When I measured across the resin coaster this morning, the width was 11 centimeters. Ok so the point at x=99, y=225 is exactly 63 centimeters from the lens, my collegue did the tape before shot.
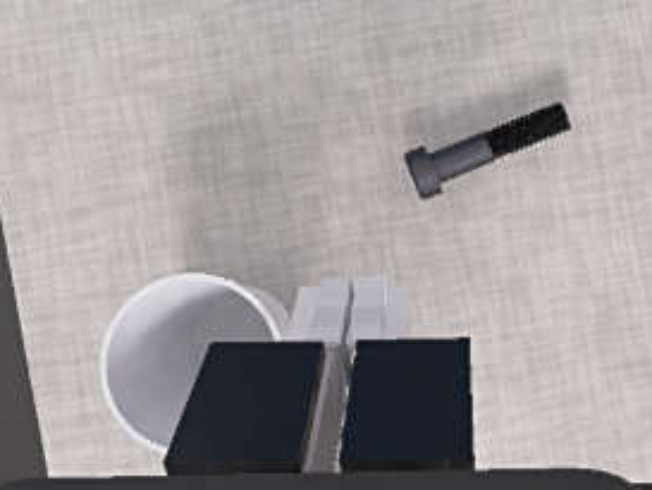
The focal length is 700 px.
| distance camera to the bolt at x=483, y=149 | 54 centimeters |
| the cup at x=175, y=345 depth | 58 centimeters |
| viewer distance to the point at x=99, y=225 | 63 centimeters |
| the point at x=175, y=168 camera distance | 62 centimeters |
